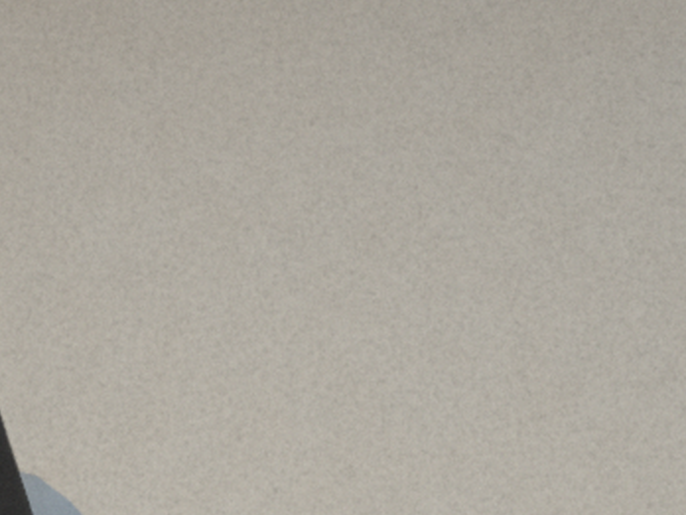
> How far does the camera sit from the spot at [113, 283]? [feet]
Somewhere near 7 feet.
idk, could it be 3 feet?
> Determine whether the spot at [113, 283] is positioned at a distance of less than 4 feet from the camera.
No
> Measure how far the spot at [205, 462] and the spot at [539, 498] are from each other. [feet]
1 foot or so.
